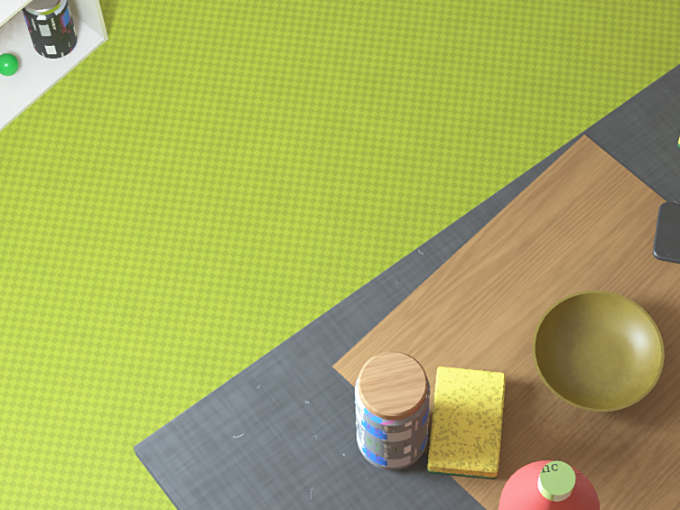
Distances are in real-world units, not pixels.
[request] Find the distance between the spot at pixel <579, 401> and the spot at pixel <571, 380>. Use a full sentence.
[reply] Taking depth into account, the spot at pixel <579, 401> and the spot at pixel <571, 380> are 0.03 metres apart.
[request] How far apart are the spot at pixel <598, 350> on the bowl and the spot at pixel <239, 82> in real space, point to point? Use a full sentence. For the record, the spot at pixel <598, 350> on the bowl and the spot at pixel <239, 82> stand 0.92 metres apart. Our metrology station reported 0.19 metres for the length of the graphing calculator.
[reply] The straight-line distance between the spot at pixel <598, 350> on the bowl and the spot at pixel <239, 82> is 0.92 metres.
